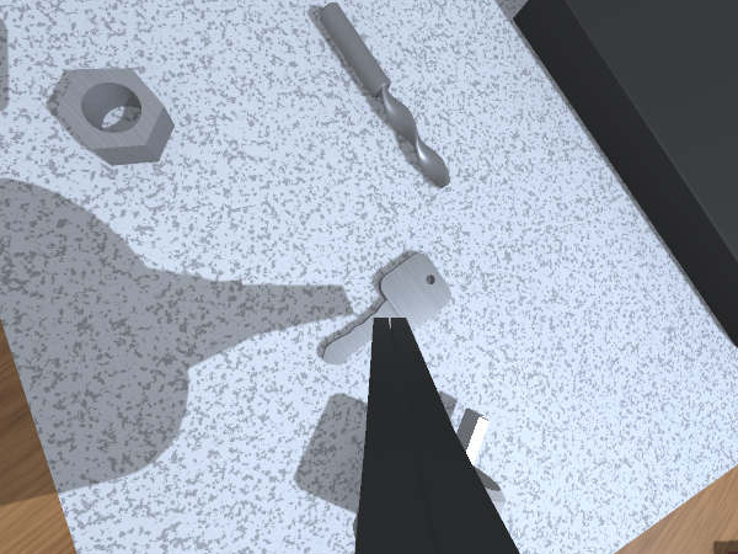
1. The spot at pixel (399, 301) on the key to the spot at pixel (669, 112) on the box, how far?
15.1 centimeters
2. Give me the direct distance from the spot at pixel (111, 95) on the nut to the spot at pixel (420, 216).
11.8 centimeters
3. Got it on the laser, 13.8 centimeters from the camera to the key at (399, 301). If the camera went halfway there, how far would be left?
6.9 centimeters
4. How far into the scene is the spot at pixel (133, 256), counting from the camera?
11.7 centimeters
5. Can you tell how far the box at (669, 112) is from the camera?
15.8 centimeters
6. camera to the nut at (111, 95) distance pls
11.3 centimeters
